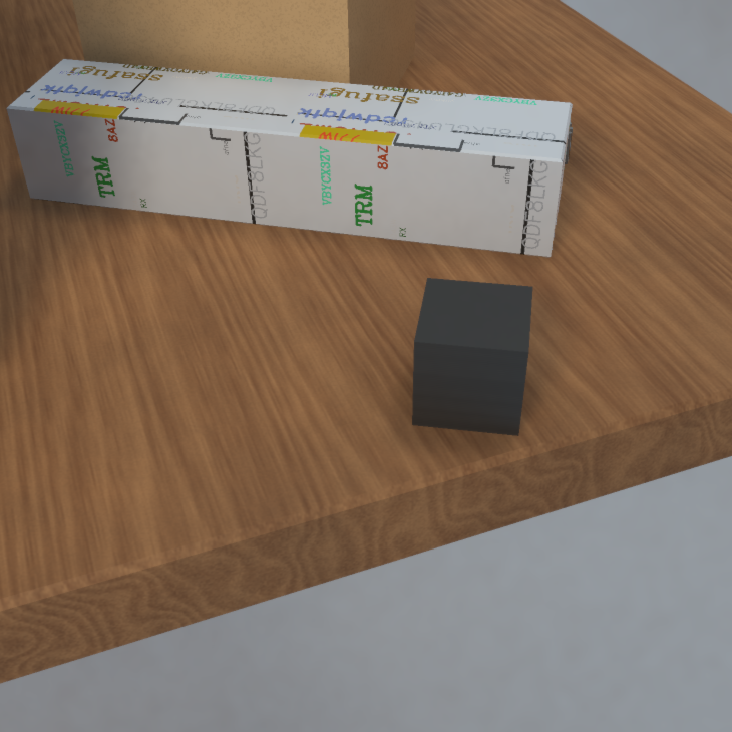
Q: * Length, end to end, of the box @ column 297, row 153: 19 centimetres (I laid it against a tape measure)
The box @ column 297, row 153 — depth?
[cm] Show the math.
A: Physical size = 19.0 cm (your figure)
Edge pixels: (9, 117), (562, 180)
Size in pixels = sqrt((562 - 9)**2 + (180 - 117)**2) = 557 px
Focal length ~ 980 px
Depth = focal length * physical size / size in pixels = 980 * 19.0 / 557 = 33.4 cm
